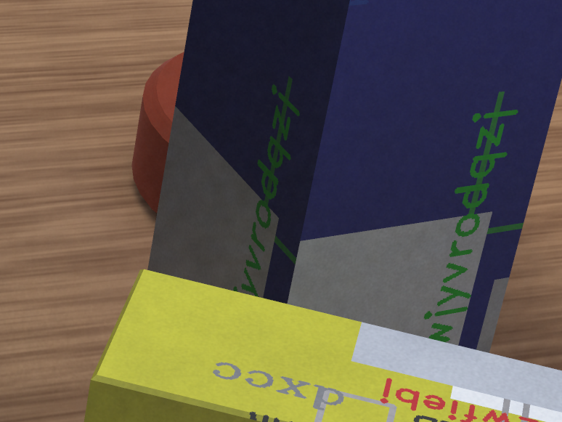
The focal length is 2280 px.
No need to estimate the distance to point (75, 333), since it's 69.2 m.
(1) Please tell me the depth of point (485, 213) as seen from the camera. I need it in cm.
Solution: 57.2 centimeters
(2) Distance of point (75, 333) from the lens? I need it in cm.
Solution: It looks closer to 69.2 centimeters, so I'd double-check that 69.2 m.
